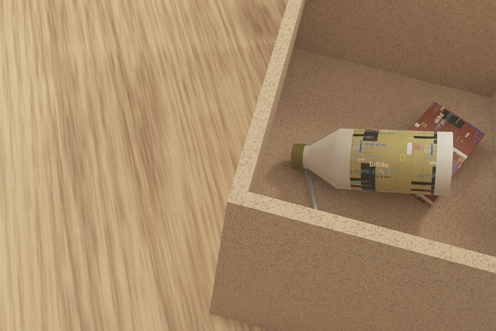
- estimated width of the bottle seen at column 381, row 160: 2.6 inches.
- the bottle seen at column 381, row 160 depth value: 21.4 inches.
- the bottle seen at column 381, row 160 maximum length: 6.6 inches.
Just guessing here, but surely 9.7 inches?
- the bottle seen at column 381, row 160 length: 6.6 inches.
